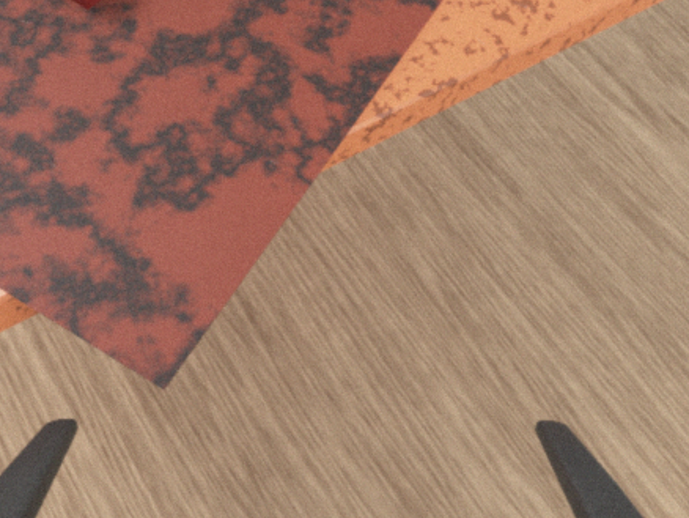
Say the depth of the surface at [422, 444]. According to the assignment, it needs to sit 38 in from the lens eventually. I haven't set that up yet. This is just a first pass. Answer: 36 in
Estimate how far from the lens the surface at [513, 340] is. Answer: 40.7 in
